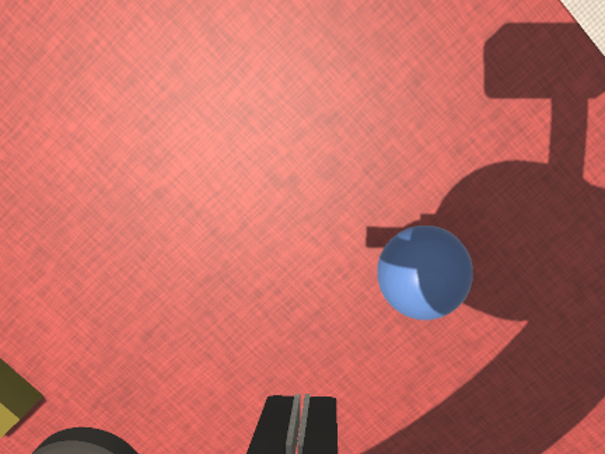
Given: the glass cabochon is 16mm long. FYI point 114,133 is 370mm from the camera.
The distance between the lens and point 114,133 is 370mm.
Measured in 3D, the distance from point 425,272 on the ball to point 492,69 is 131mm.
